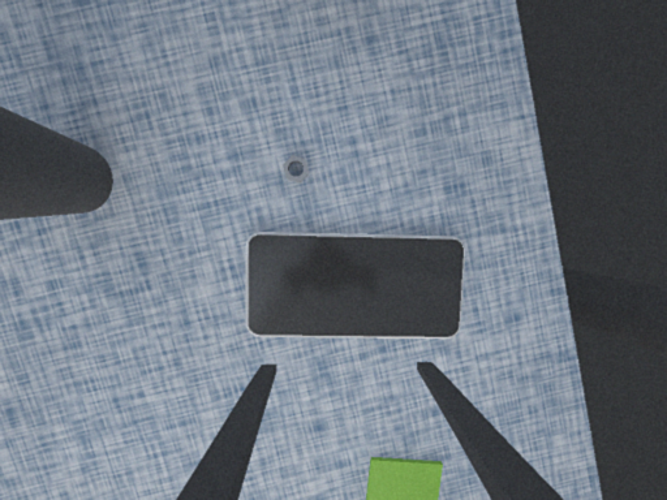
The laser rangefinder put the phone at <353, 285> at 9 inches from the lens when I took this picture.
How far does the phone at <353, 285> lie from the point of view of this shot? Based on your figure, 9 inches.
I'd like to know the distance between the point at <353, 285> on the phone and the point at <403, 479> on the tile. I get 6 inches.
